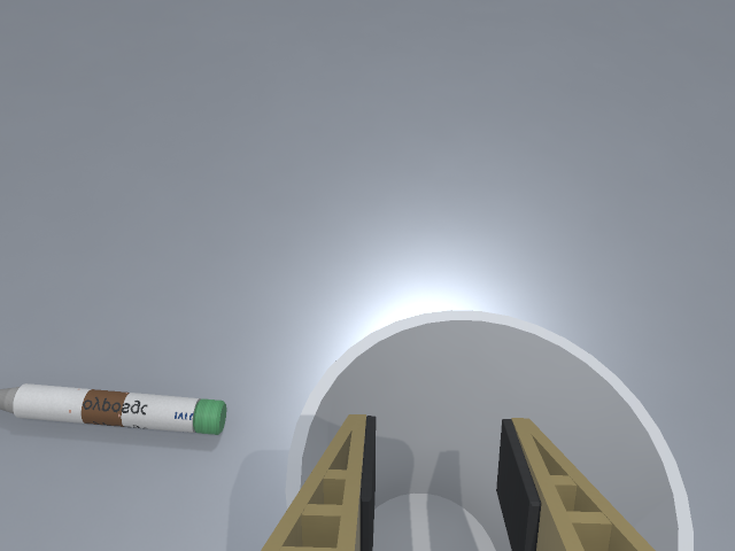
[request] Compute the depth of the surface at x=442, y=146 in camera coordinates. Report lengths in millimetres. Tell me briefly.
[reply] Estimated at 343 millimeters.
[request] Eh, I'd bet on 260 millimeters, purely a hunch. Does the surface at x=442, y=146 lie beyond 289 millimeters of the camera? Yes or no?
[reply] Yes
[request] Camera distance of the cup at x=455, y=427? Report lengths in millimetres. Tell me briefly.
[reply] Roughly 183 millimeters from the viewpoint.
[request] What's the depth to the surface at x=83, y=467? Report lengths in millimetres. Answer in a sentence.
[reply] I'd say 218 millimeters.
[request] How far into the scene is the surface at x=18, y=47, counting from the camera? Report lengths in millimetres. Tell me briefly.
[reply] 377 millimeters, roughly.
